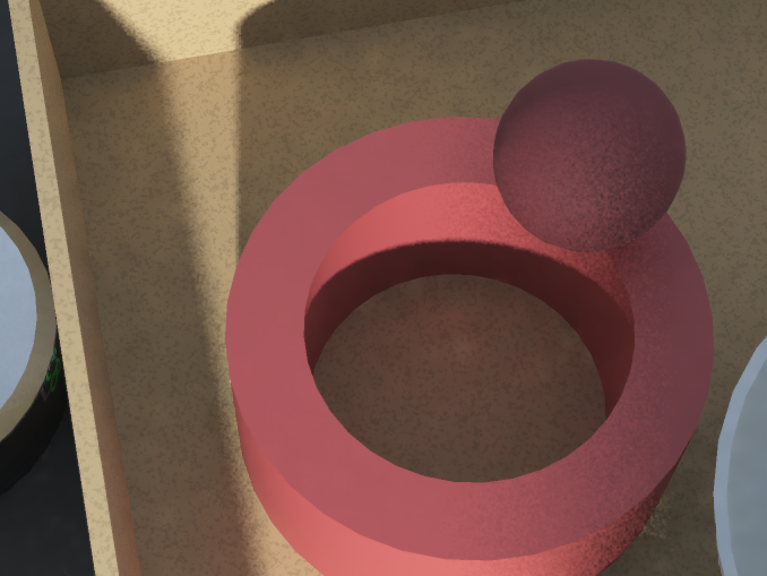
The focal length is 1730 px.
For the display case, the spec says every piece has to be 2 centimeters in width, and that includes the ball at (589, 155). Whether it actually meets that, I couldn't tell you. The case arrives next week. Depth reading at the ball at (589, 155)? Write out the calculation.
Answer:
True span ≈ 4.2 cm
Edge pixels: (493, 149), (684, 161)
Span in the image = √((684 - 493)² + (161 - 149)²) = 191 px
Distance = focal length · true span / span in the image = 1730 · 4.2 / 191 = 38.0 cm
